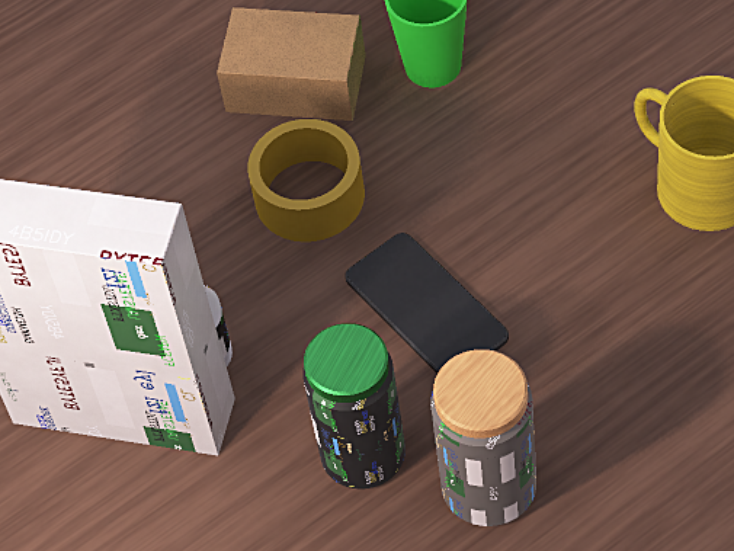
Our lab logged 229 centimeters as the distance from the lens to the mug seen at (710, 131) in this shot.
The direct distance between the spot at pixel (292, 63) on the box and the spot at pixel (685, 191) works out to 44 centimeters.
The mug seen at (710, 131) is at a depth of 229 centimeters.
